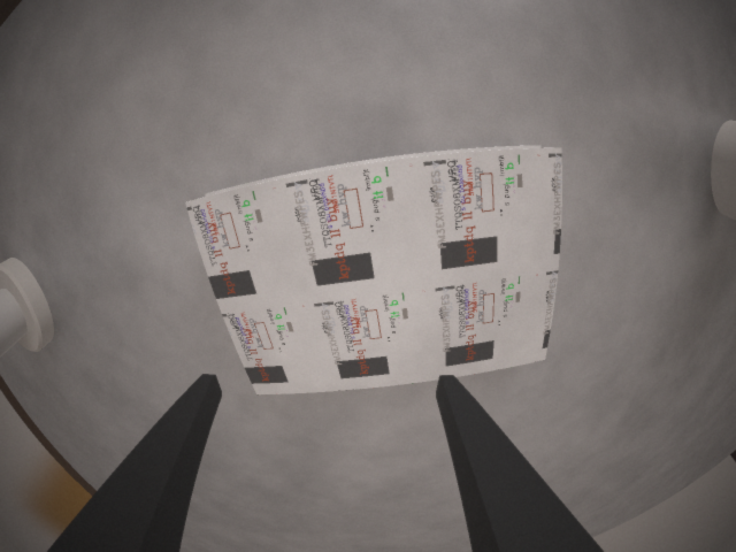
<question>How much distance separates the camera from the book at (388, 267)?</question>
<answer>142 millimeters or so.</answer>
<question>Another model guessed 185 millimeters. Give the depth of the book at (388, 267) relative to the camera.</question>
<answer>Approximately 142 millimeters.</answer>
